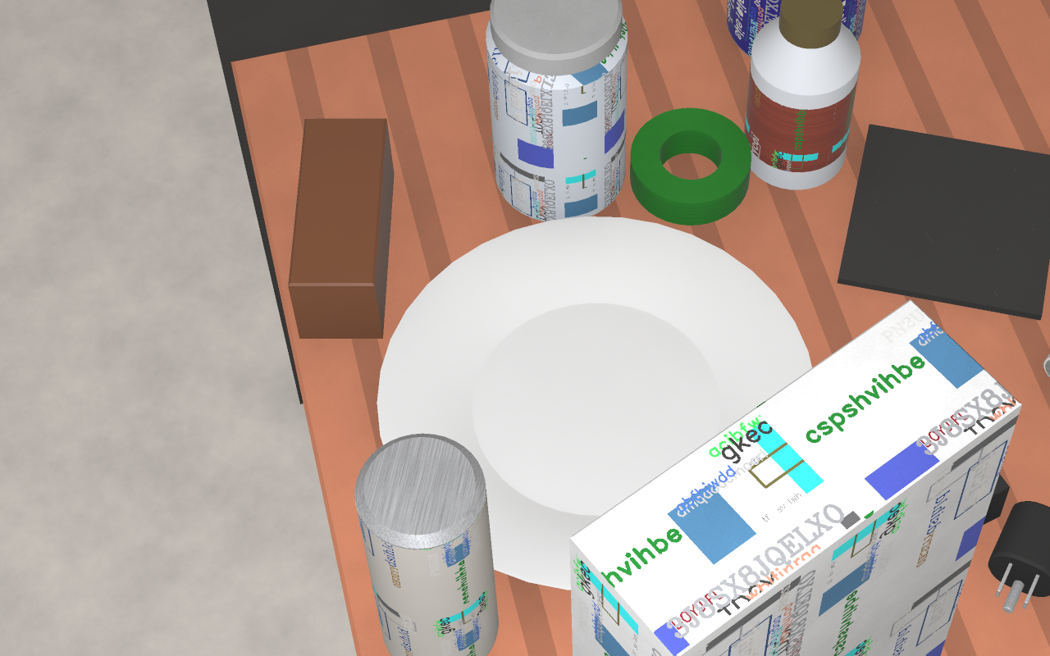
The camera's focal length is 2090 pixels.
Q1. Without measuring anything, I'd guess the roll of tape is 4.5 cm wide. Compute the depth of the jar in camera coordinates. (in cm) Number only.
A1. 98.8

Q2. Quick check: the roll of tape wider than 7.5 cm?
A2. nope

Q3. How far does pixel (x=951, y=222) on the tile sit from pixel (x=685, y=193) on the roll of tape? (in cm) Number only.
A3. 13.6

